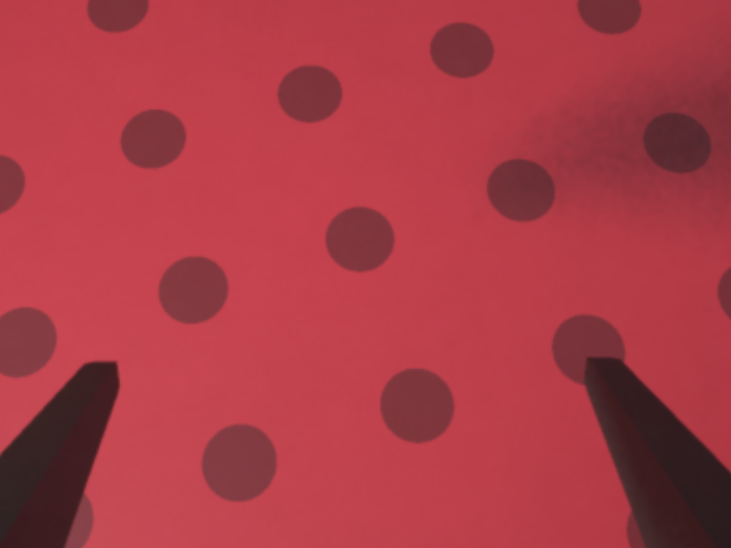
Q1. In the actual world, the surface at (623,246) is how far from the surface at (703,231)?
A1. 0.019 meters

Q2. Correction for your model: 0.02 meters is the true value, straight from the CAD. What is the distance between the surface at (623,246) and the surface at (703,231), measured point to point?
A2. 0.02 meters

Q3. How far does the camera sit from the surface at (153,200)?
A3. 0.21 meters

